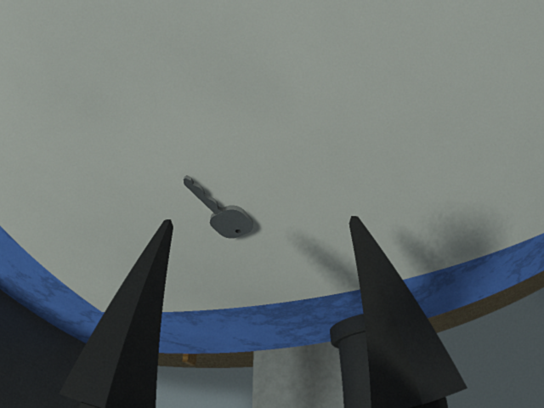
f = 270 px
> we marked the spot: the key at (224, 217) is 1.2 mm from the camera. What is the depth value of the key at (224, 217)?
About 172 mm, going by the photo. Is 1.2 mm a typo?
